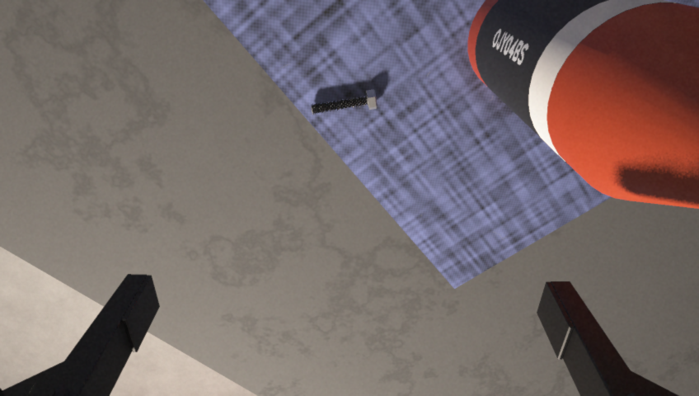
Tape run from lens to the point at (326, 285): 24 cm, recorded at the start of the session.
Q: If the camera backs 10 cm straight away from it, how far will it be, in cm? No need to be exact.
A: 34 cm
